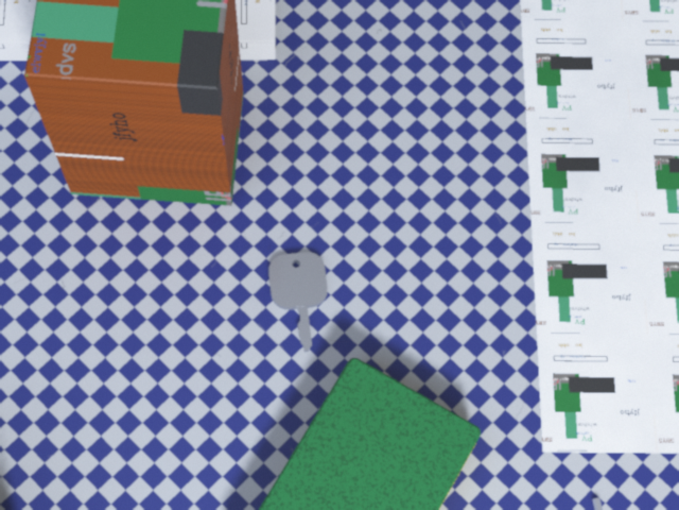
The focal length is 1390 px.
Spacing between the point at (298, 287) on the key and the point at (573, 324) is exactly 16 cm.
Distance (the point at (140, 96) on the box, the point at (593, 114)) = 29.8 cm
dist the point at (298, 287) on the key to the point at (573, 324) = 16 cm
